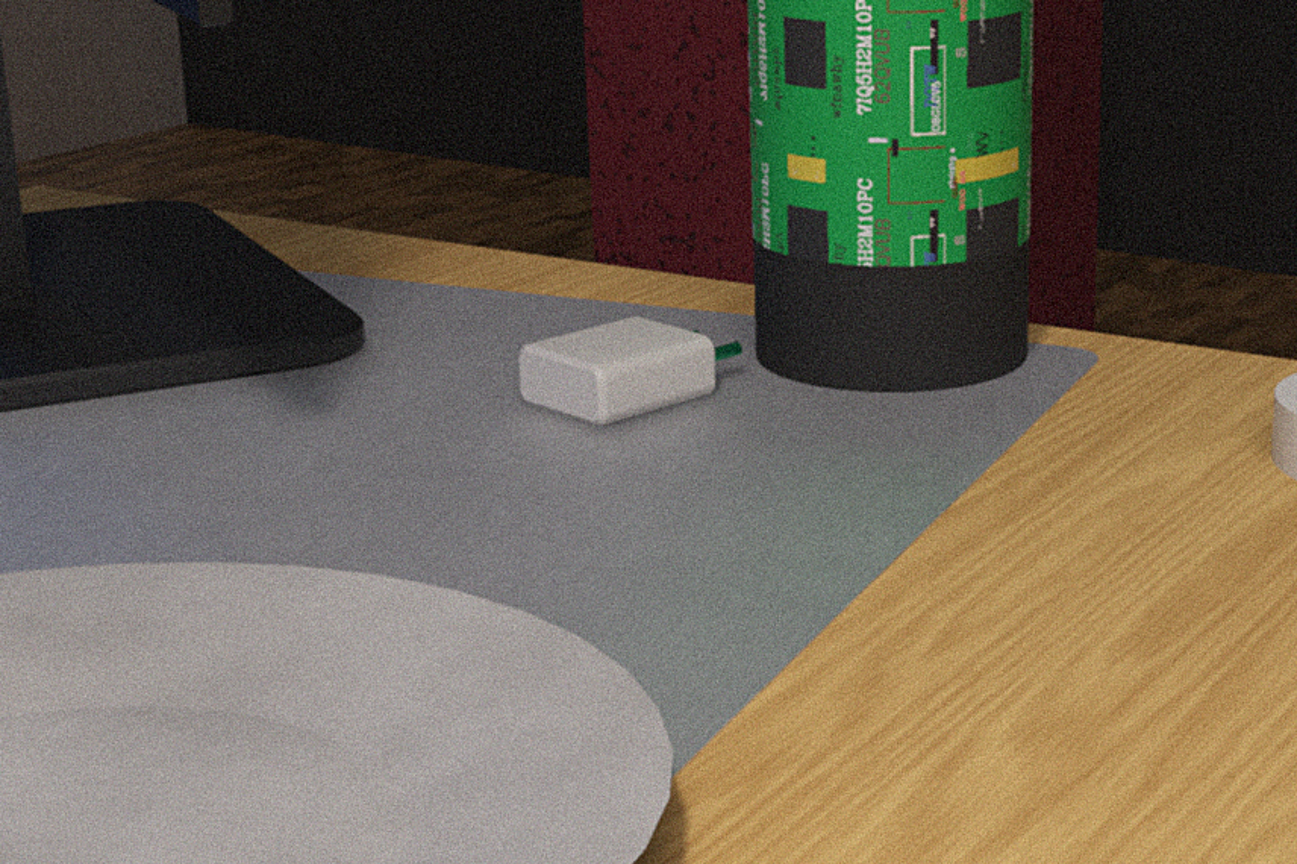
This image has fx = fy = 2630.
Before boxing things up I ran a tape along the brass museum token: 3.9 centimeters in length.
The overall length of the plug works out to 5.9 centimeters.
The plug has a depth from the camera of 77.2 centimeters.
